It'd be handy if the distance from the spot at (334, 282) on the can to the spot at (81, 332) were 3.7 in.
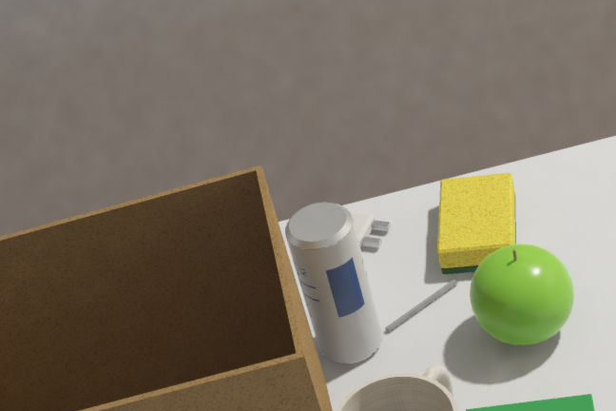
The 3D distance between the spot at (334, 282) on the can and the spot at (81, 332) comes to 7.8 in.
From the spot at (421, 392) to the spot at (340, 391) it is 5.5 in.
